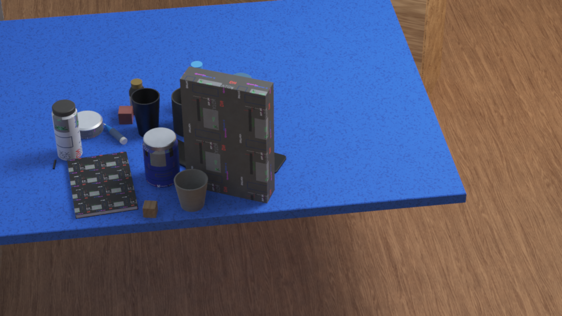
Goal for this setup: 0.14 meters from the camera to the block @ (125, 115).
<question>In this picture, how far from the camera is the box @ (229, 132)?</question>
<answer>I'd say 2.85 meters.</answer>
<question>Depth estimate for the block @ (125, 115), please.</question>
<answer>Close to 3.19 meters.</answer>
